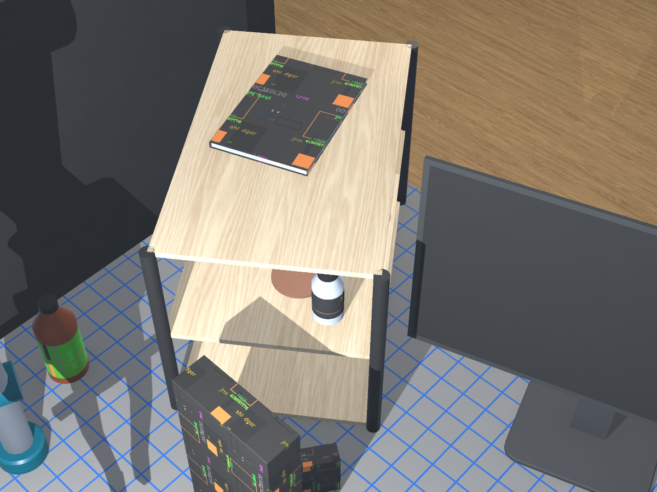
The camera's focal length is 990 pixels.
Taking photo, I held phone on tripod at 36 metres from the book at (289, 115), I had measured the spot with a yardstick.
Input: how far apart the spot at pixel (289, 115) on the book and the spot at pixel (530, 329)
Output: The distance is about 0.47 metres.
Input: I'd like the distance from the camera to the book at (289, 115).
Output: Roughly 1.48 metres. The 36 metres figure must have the wrong number or unit.
